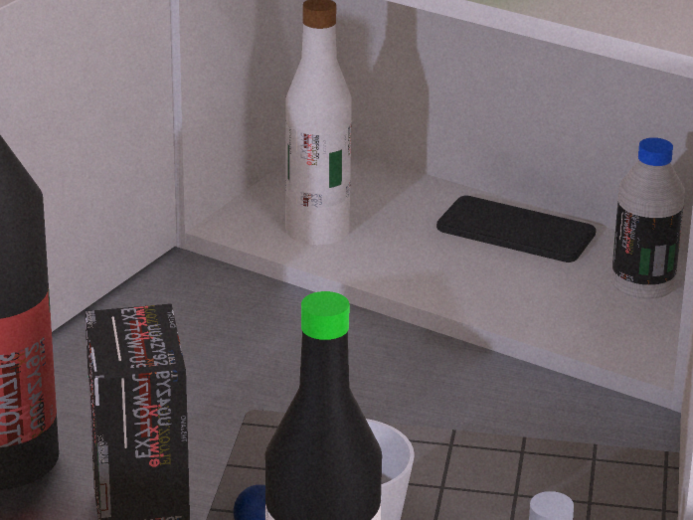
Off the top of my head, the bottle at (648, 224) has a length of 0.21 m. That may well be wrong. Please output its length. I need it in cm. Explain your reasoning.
Distance from the camera ≈ 181.2 cm
Edge pixels: (641, 297), (657, 138)
Apparent size = sqrt((657 - 641)^2 + (297 - 138)^2) = 160 px
Focal length ≈ 2030 px
Real size = distance from the camera * apparent size / focal length = 181.2 * 160 / 2030 = 14.3 cm
